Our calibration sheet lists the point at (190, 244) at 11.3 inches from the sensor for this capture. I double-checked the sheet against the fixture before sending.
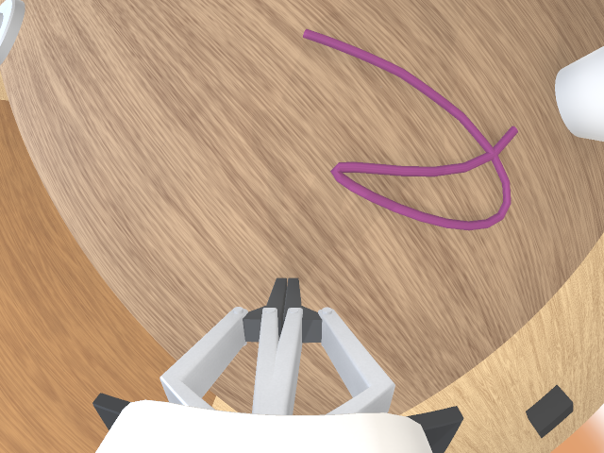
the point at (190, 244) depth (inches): 11.3
